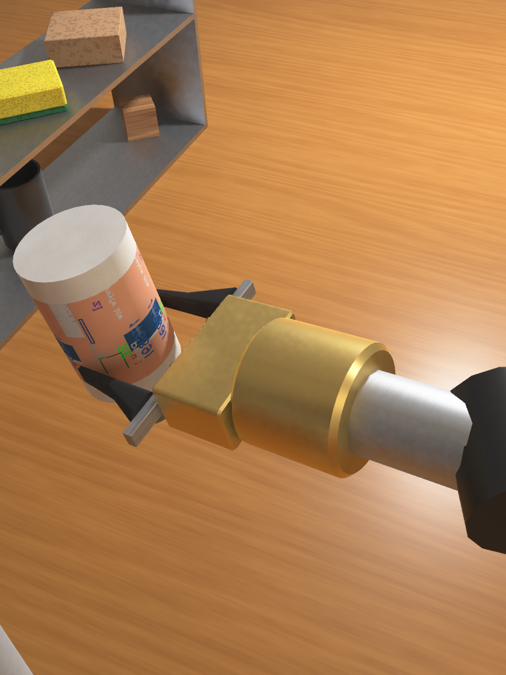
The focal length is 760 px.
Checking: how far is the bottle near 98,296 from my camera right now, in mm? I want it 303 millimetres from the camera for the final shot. about 383 millimetres
